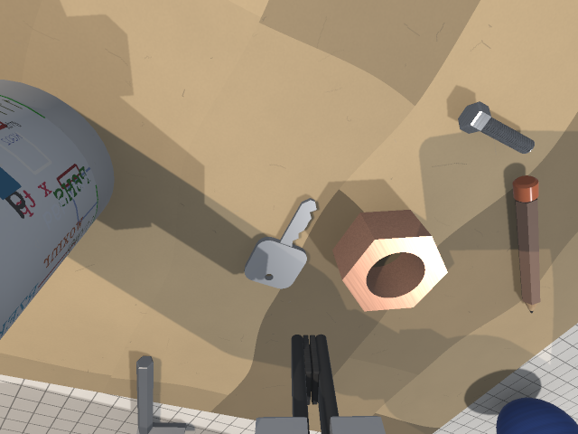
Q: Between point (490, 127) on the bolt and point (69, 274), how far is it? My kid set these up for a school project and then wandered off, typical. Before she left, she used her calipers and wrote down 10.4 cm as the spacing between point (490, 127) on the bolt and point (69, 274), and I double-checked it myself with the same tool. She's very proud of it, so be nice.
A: 10.4 cm
